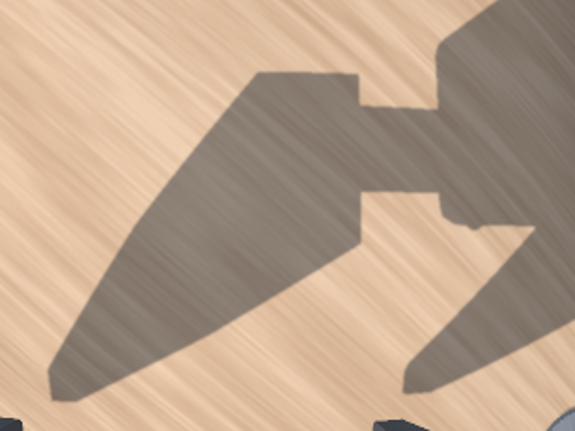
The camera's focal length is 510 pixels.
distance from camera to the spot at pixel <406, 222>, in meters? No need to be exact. 0.11
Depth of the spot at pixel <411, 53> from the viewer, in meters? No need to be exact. 0.11
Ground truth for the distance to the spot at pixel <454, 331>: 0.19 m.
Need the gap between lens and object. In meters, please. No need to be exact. 0.19
